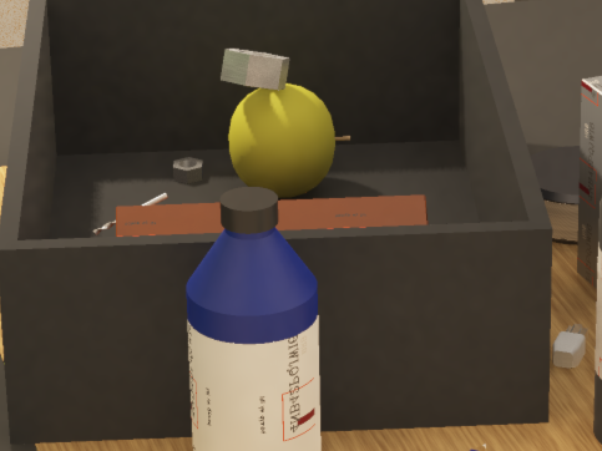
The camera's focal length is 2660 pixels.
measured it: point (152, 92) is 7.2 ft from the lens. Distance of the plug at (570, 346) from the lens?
roughly 6.1 ft
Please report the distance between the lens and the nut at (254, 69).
roughly 6.8 ft
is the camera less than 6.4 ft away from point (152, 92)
no
